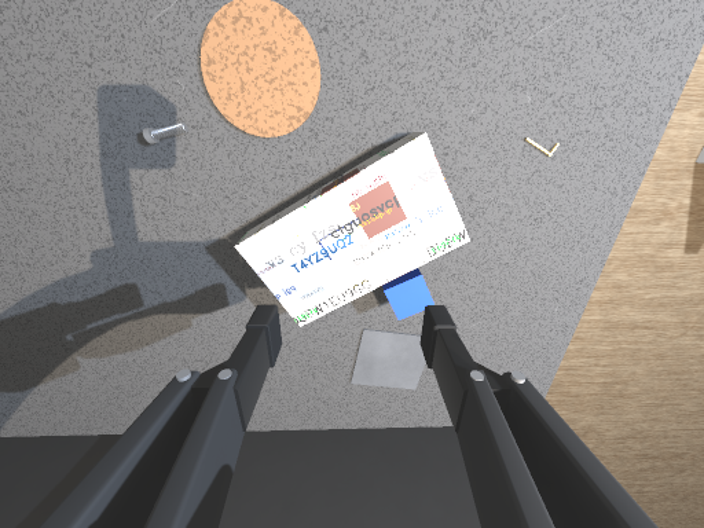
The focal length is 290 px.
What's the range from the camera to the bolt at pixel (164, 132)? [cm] About 24.8 cm
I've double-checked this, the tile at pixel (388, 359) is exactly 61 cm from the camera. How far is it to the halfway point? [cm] 30.5 cm
